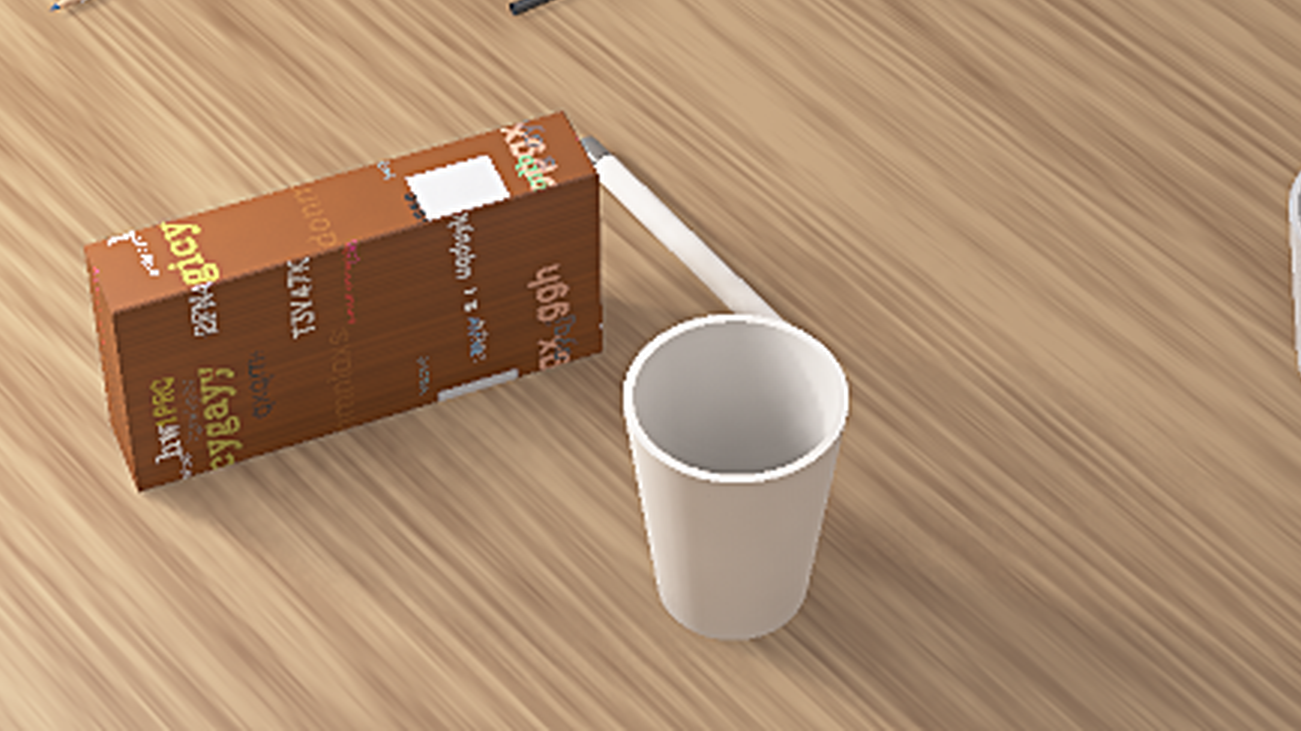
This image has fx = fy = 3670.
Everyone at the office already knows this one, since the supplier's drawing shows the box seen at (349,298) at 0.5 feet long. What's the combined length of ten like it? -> That comes to 5 feet.
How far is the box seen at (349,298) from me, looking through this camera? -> The depth is 3.5 feet.
